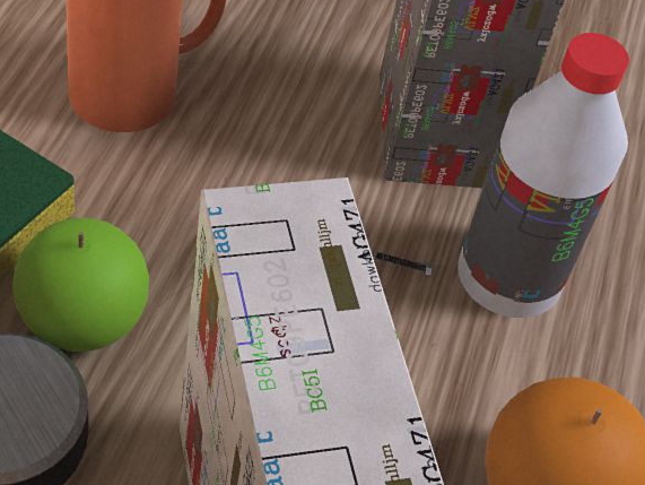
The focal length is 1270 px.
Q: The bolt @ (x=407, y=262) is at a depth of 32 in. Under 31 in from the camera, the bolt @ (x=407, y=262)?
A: Nope.
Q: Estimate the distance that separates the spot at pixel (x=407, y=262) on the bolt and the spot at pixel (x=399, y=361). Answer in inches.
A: Straight line: 11.7 in.
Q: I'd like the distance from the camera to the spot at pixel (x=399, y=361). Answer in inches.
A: That's 20.4 in.
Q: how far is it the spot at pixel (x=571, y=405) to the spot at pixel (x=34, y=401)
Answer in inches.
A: It comes to 11.1 in.
